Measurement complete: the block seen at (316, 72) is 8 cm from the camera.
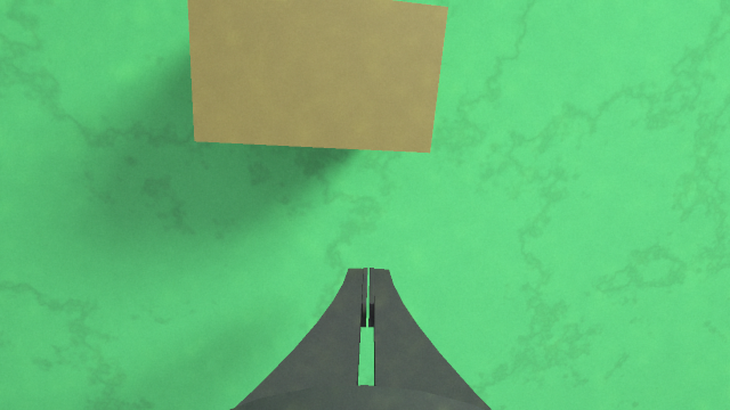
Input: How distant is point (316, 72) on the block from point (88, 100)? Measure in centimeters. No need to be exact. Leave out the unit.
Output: 8
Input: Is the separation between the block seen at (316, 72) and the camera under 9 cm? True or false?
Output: True
